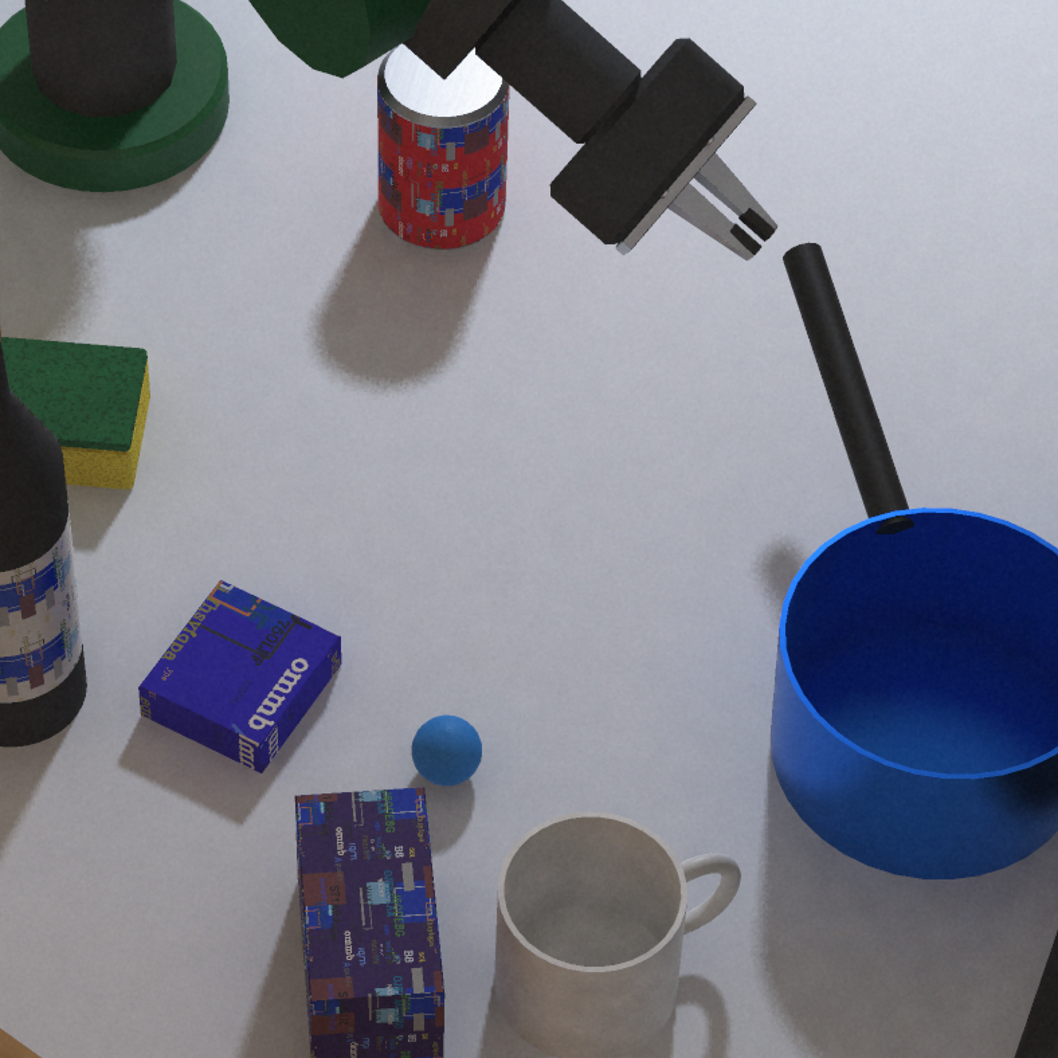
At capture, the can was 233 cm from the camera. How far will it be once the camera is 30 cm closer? Going by the figure you gave, it's 203 cm.
